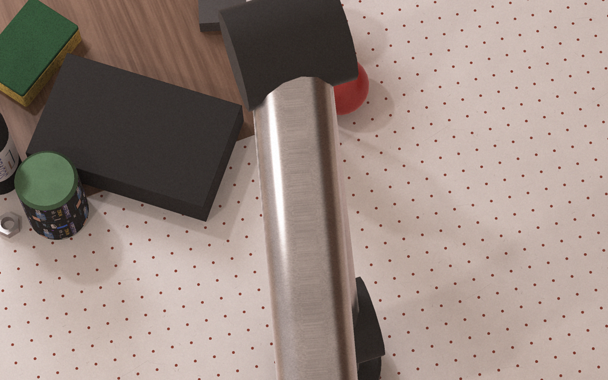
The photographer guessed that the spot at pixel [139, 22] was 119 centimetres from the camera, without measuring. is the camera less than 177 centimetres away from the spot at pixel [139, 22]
no

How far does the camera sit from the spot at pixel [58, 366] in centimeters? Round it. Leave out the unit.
225

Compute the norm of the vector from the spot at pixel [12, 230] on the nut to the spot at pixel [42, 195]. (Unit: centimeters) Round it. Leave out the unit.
11

